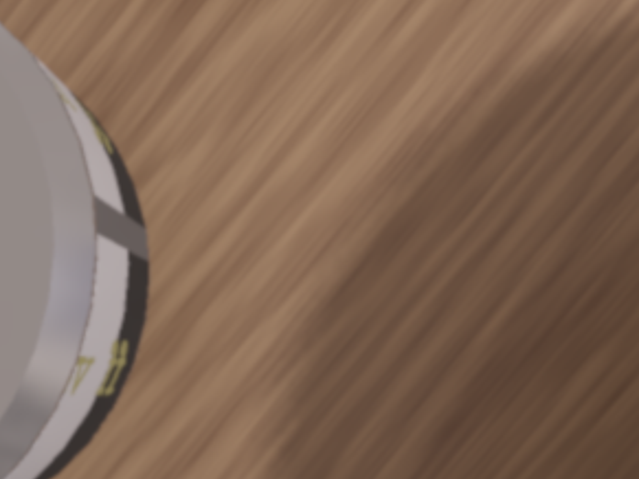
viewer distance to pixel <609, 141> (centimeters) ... 12.6
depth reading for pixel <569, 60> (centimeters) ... 12.8
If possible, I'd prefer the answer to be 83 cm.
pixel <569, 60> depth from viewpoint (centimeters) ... 12.8
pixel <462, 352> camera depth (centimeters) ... 12.1
